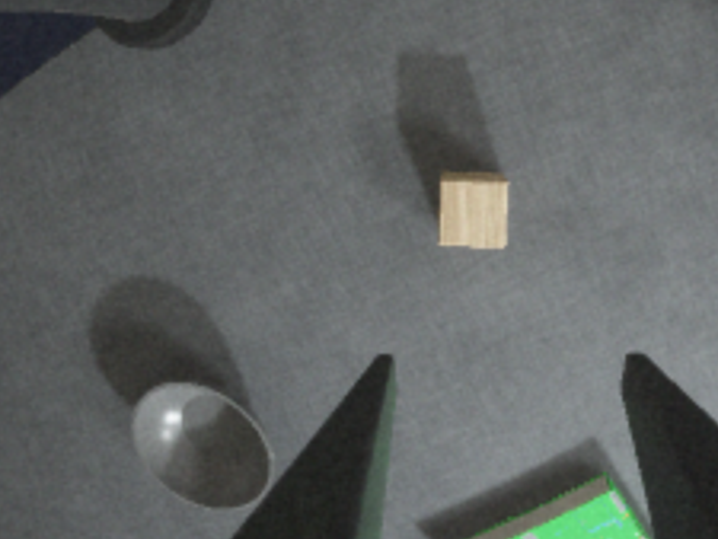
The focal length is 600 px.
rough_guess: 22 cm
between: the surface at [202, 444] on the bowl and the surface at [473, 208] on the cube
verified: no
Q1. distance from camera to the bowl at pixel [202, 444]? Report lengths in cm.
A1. 43.6

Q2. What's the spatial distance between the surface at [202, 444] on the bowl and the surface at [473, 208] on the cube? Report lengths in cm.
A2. 27.2

